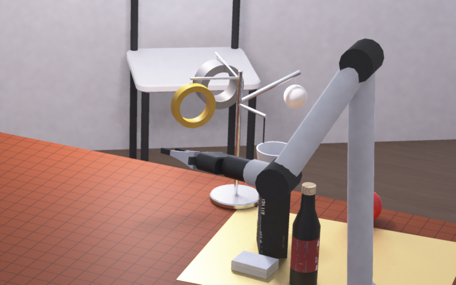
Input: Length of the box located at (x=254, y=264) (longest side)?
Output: Approximately 0.1 m
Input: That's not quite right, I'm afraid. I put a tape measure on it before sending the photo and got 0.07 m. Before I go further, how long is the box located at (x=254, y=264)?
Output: 0.07 m
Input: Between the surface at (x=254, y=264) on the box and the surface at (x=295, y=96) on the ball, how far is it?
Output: Approximately 0.36 m
